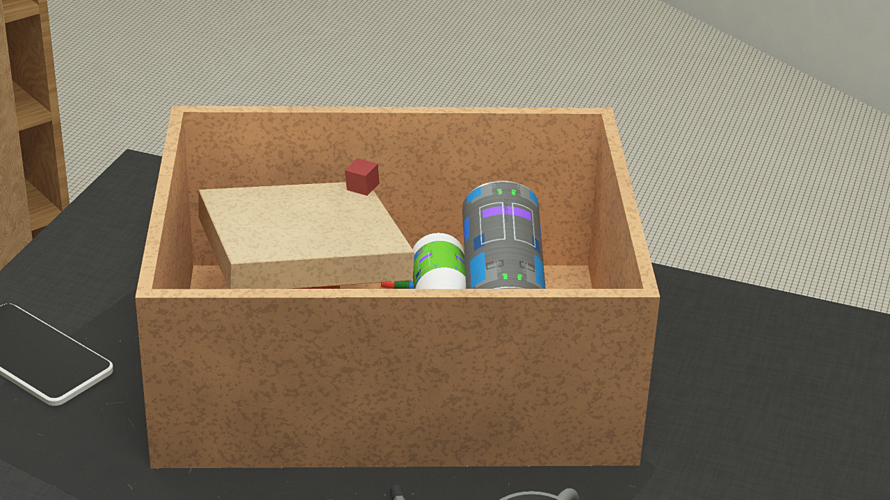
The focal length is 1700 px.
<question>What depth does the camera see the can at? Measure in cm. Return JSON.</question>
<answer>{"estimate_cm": 141}</answer>
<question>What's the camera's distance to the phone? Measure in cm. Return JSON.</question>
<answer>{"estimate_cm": 148}</answer>
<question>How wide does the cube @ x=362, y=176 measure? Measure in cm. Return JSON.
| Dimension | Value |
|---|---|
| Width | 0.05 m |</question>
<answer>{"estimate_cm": 5}</answer>
